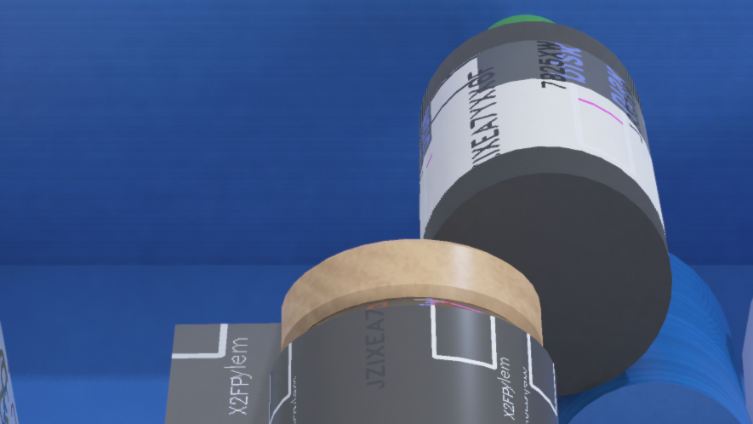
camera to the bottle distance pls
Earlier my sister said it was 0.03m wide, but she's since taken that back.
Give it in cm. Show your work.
Actual span ≈ 5.9 cm
Edges: (420, 228), (655, 184)
Apparent span = √((655 − 420)² + (228 − 184)²) = 239 px
Focal length ≈ 2940 px
Distance from the camera = focal length × actual span ÷ apparent span = 2940 × 5.9 ÷ 239 = 72.6 cm
